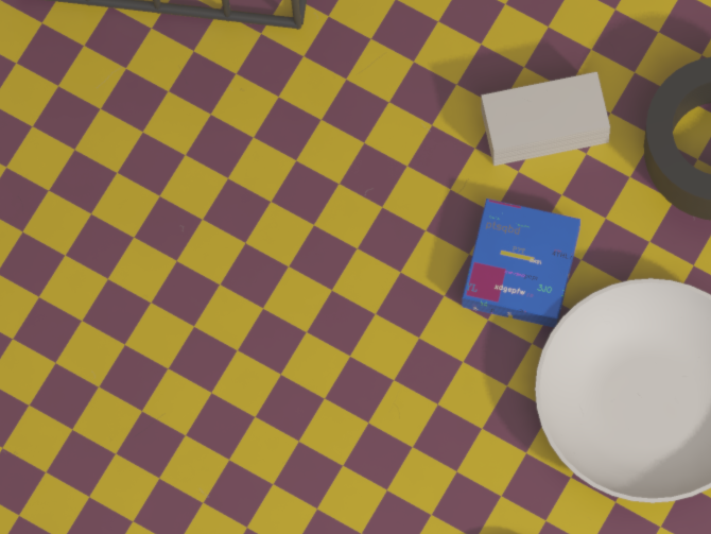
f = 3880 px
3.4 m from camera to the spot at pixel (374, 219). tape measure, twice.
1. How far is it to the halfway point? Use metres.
1.7 m
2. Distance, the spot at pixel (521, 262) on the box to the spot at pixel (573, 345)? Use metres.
about 0.09 m
